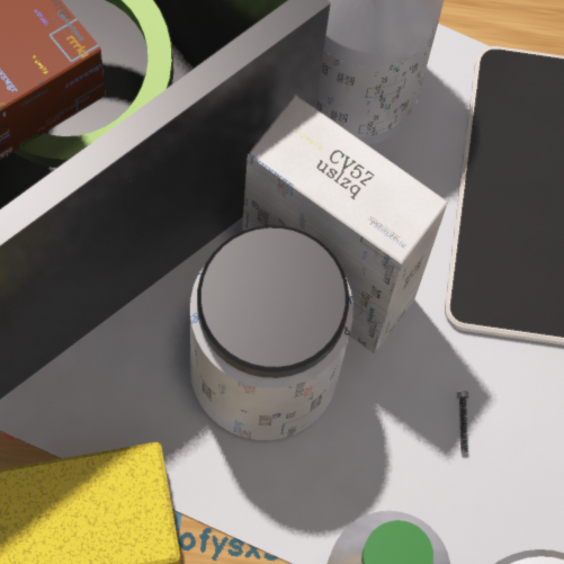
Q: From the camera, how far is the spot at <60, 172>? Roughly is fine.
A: 96 cm
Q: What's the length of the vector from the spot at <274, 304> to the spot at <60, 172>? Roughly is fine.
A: 13 cm
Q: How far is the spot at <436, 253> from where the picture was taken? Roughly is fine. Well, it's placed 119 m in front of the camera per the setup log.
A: That 119 m doesn't fit this picture. I'd estimate 119 cm.
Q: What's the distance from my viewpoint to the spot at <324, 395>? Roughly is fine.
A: 111 cm
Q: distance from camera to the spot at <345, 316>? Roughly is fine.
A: 104 cm
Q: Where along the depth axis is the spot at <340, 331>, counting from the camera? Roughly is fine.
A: 103 cm
